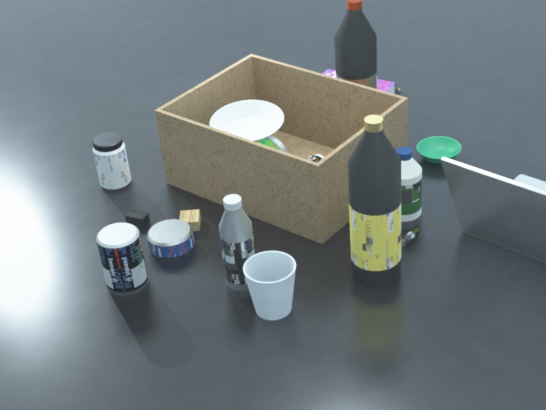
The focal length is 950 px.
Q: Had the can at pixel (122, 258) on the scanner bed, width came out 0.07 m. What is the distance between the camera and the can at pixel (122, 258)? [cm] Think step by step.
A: True size: about 7.0 cm (given)
Opposite edges: (101, 263), (143, 254)
Size in the image = sqrt((143 - 101)^2 + (263 - 254)^2) = 43 px
Distance = focal length * true size / size in the image = 950 * 7.0 / 43 = 154.7 cm
